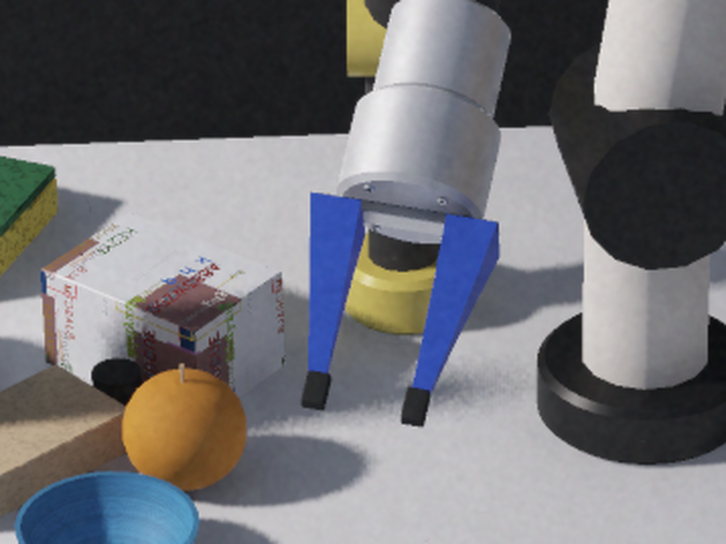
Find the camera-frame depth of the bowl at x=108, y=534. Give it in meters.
2.43 meters.

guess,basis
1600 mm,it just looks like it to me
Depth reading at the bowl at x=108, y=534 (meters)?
2.43 meters.

